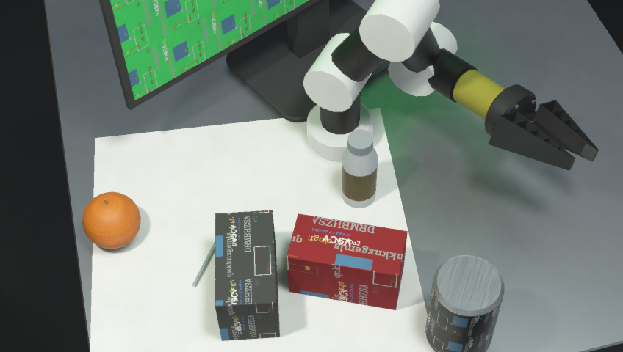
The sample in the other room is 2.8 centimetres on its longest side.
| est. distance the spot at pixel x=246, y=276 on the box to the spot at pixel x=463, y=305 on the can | 24 centimetres. |
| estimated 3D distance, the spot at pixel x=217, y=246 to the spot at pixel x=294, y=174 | 20 centimetres. |
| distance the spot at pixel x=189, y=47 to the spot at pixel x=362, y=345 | 41 centimetres. |
